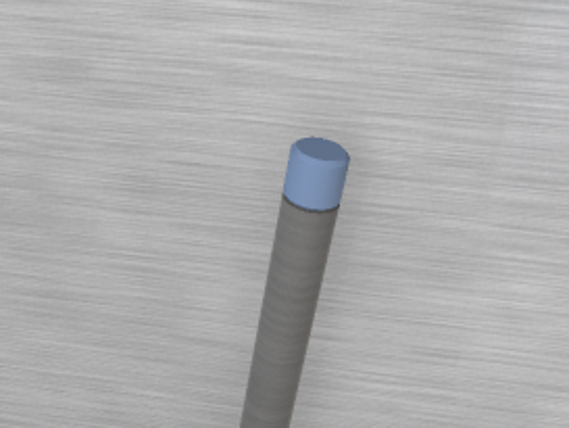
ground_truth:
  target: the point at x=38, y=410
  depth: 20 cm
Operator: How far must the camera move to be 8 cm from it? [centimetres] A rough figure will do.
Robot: 12 cm
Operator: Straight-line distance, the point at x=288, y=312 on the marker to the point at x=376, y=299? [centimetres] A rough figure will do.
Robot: 2 cm
